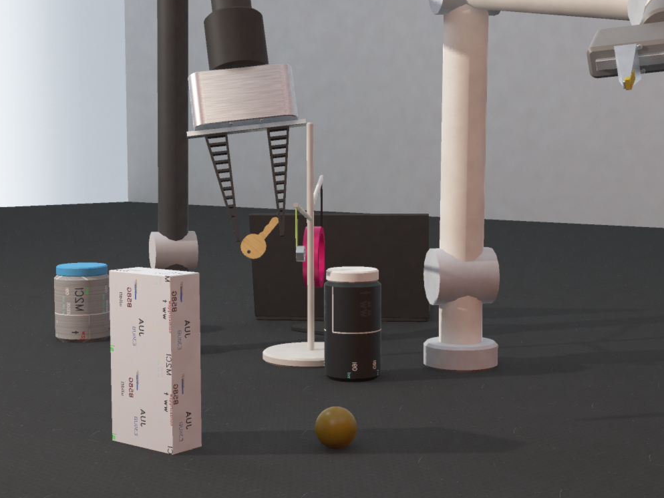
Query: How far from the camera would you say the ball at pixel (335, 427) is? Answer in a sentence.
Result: The camera is 1.134 metres from the ball at pixel (335, 427).
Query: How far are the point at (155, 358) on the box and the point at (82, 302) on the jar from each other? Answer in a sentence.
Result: It's about 0.686 metres.
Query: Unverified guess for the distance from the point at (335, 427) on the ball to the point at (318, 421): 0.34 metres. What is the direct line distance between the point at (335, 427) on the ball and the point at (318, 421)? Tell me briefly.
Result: 0.021 metres
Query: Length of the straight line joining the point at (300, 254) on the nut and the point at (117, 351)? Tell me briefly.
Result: Estimated: 0.363 metres.
